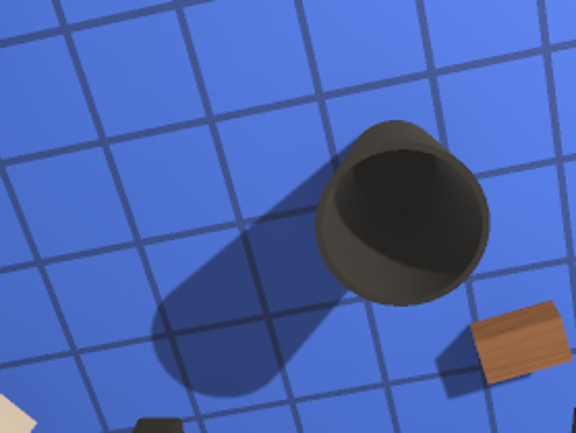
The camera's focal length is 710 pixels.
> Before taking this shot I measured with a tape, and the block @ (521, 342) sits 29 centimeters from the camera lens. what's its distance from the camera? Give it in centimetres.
The answer is 29 centimeters.
